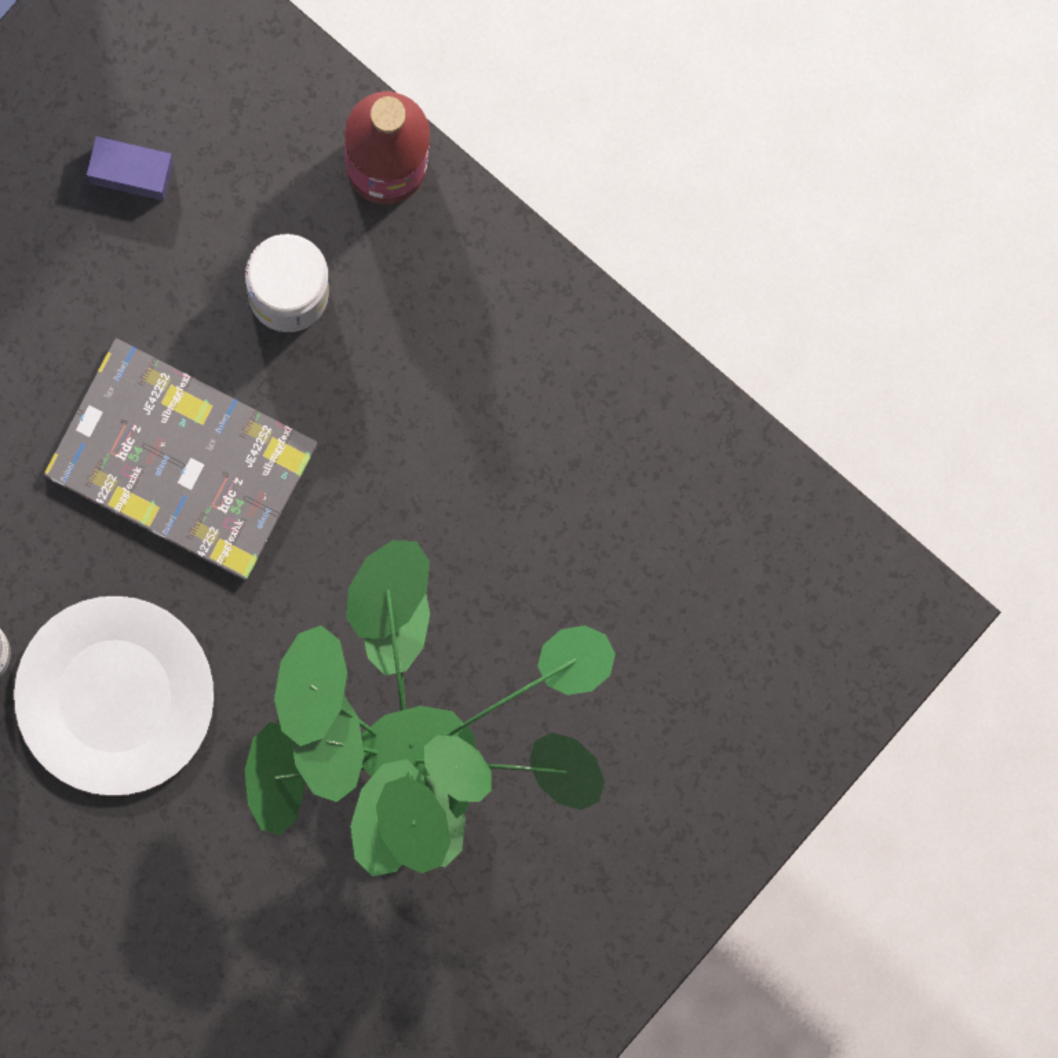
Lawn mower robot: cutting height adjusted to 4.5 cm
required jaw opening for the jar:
7 cm
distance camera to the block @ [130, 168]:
513 cm
